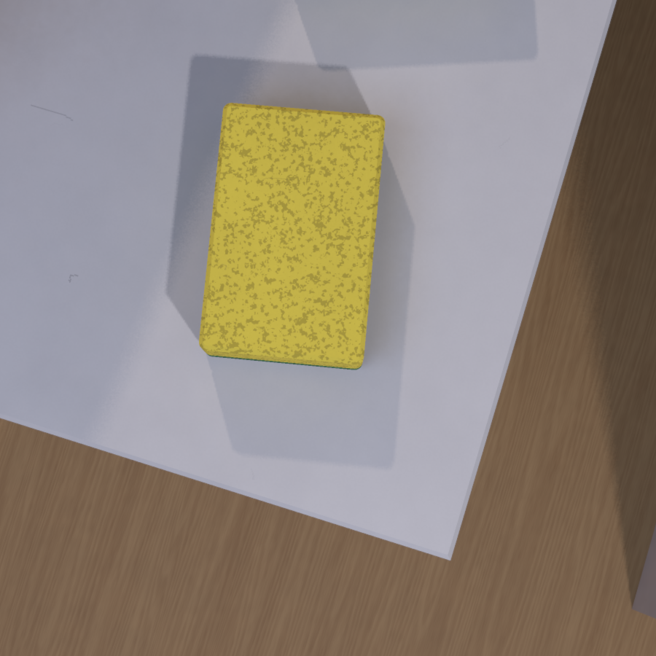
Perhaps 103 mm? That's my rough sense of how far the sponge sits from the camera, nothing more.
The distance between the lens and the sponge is 604 mm.
